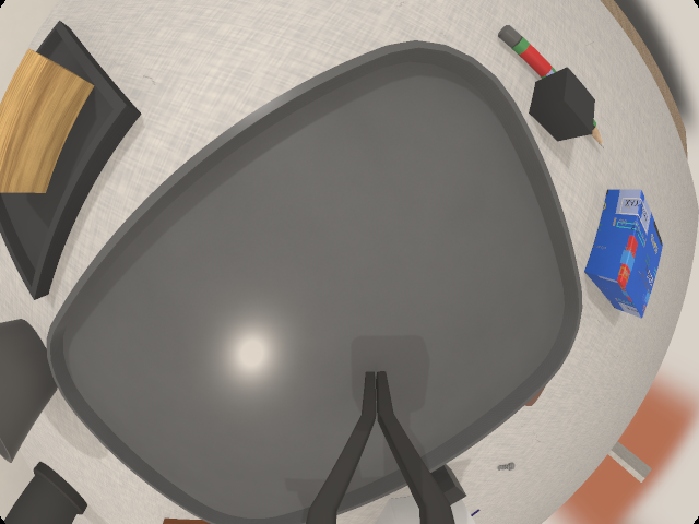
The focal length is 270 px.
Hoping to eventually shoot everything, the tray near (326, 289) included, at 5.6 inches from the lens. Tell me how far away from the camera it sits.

The depth is 4.4 inches.

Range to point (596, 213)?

I'd estimate 5.2 inches.

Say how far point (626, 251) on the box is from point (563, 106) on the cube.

About 4 inches.

